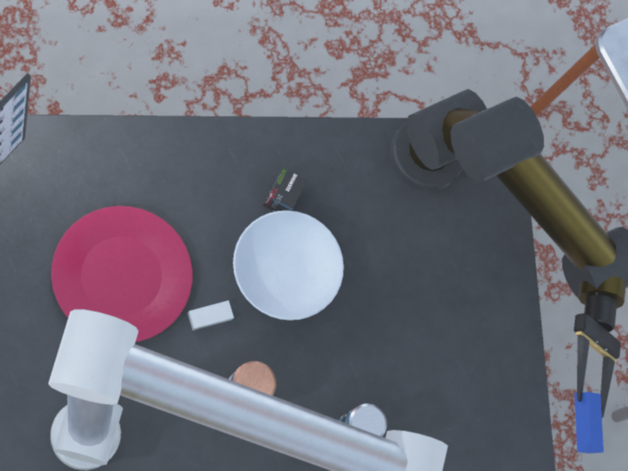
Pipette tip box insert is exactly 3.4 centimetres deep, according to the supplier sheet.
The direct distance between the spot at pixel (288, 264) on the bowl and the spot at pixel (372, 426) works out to 35 centimetres.
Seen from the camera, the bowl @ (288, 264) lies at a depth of 281 centimetres.
